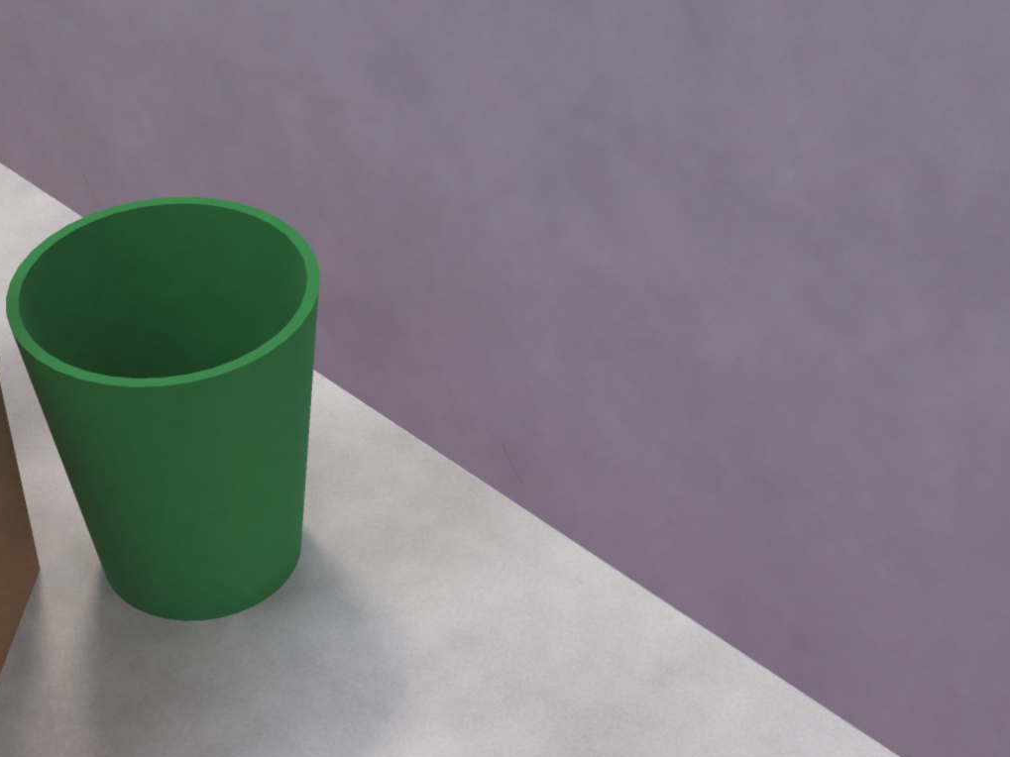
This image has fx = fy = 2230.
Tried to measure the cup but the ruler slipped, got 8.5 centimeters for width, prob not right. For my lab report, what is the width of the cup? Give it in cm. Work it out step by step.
Depth ≈ 53.5 cm
Opposite edges: (38, 398), (310, 417)
Apparent size = √((310 − 38)² + (417 − 398)²) = 273 px
True size = depth × apparent size / focal length = 53.5 × 273 / 2230 = 6.5 cm
